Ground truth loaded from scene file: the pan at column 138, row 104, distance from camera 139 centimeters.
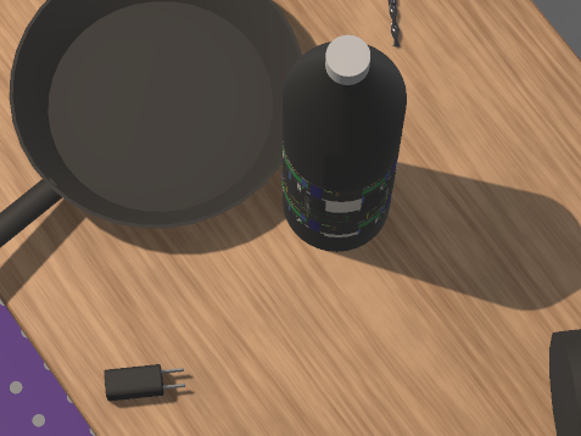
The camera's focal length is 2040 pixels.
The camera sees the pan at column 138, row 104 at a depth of 139 centimeters.
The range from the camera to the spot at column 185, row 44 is 140 centimeters.
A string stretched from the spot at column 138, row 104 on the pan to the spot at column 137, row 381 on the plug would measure 20 centimeters.
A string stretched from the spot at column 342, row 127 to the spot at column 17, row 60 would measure 30 centimeters.
